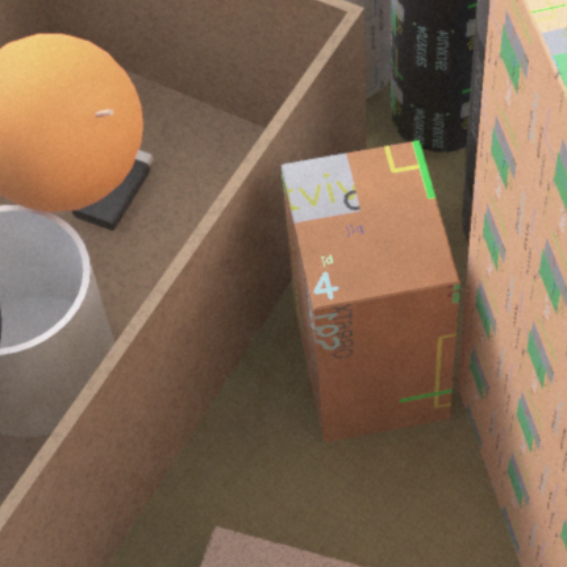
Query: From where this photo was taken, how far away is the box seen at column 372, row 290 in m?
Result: 0.613
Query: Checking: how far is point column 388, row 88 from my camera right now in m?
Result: 0.823
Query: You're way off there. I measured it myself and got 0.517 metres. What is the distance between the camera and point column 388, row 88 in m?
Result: 0.517
